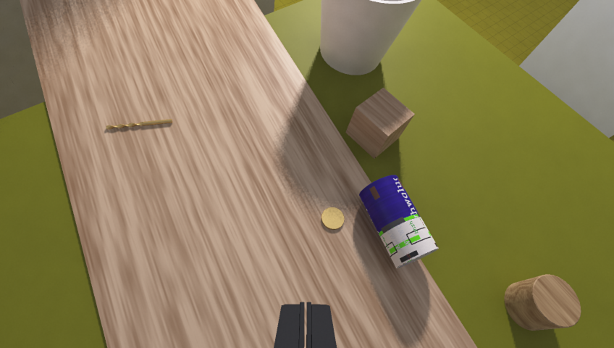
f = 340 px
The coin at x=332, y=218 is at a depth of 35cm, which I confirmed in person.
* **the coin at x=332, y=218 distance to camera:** 35cm
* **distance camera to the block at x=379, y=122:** 36cm
